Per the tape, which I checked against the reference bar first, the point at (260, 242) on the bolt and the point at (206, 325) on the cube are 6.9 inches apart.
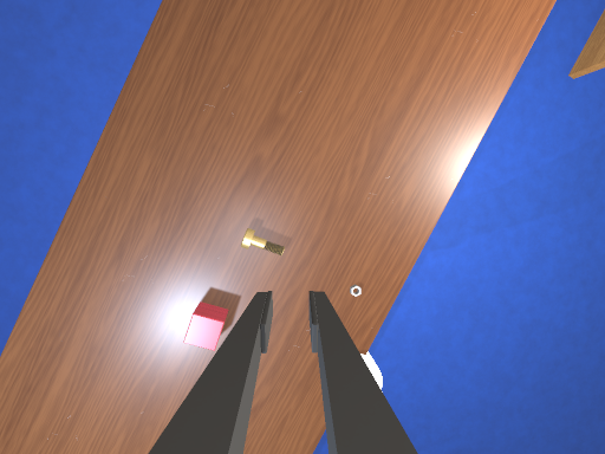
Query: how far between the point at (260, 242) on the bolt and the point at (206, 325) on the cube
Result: 6.9 inches.
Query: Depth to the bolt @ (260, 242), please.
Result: 21.1 inches.
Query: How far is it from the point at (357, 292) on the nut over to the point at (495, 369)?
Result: 77.1 inches.
